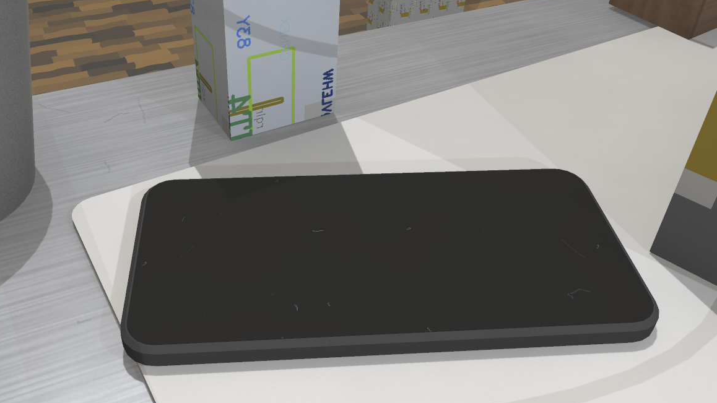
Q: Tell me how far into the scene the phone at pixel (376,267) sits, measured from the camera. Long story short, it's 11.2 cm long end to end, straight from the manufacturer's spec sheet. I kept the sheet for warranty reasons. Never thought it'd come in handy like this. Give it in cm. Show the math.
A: True span ≈ 11.2 cm (as stated)
Endpoints: (128, 274), (625, 250)
Apparent span = √((625 − 128)² + (274 − 250)²) = 498 px
Focal length ≈ 730 px
Depth = focal length × true span / apparent span = 730 × 11.2 / 498 = 16.4 cm
